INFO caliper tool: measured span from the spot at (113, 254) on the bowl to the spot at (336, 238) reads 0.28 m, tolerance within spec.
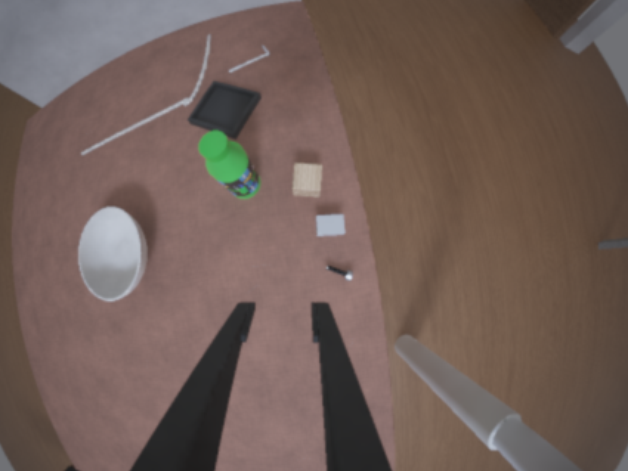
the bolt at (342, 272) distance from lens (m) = 0.264
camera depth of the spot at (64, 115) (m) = 0.292
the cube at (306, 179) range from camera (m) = 0.253
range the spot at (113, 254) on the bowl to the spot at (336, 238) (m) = 0.28
